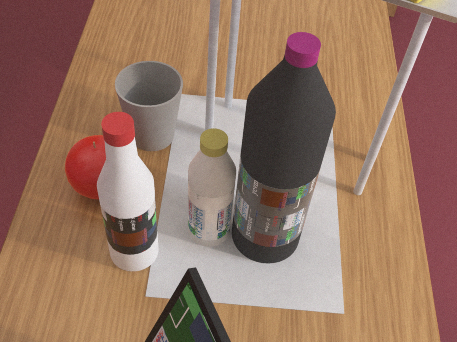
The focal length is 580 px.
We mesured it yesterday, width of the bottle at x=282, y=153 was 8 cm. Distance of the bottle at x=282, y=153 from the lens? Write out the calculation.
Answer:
Real span = 8.0 cm (as stated)
Edge pixels: (242, 136), (322, 158)
Apparent span = sqrt((322 - 242)^2 + (158 - 136)^2) = 83 px
Distance = focal length * real span / apparent span = 580 * 8.0 / 83 = 55.9 cm
